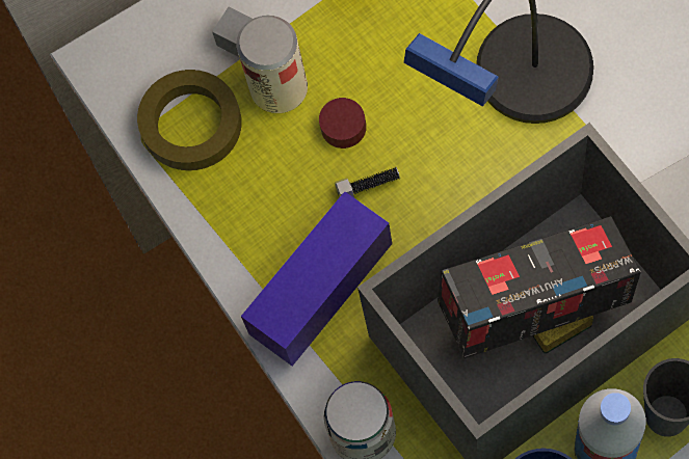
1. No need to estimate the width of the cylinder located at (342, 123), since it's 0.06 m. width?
0.06 m.
